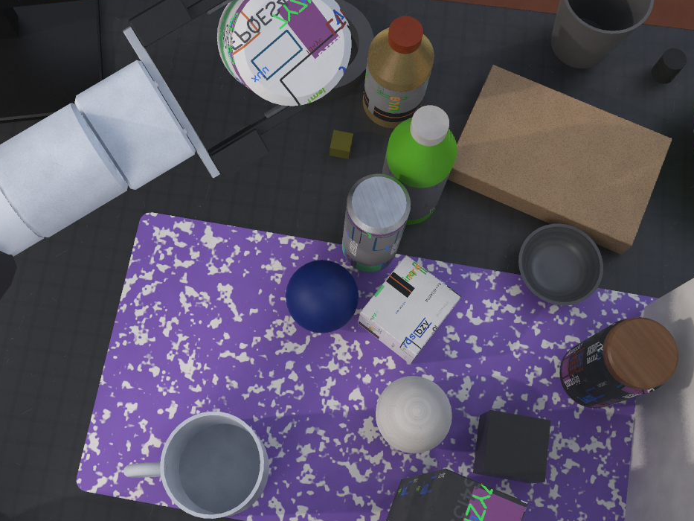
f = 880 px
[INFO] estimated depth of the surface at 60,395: 31.8 in.
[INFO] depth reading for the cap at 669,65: 34.8 in.
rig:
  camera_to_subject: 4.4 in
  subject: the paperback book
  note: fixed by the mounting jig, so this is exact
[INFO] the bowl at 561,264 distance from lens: 33.6 in.
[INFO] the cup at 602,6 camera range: 35.6 in.
